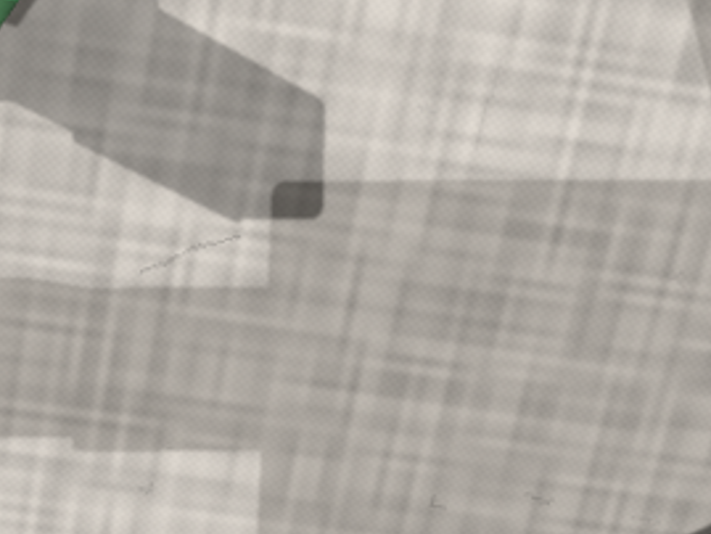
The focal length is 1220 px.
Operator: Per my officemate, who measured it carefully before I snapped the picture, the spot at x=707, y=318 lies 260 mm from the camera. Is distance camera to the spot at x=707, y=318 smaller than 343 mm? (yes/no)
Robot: Yes.
